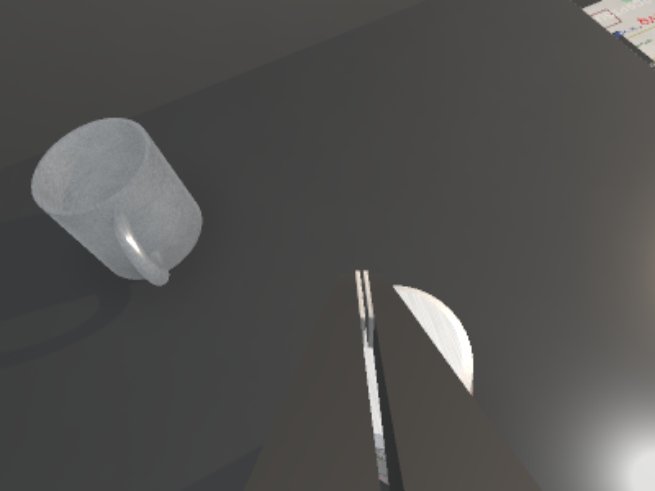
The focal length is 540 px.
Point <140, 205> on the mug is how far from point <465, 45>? 0.316 m
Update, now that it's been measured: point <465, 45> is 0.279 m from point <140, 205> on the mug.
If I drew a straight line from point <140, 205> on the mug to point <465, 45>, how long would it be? 0.279 m
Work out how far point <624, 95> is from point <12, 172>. 0.475 m
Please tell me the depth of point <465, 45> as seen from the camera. 0.417 m
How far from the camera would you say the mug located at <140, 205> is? 0.315 m
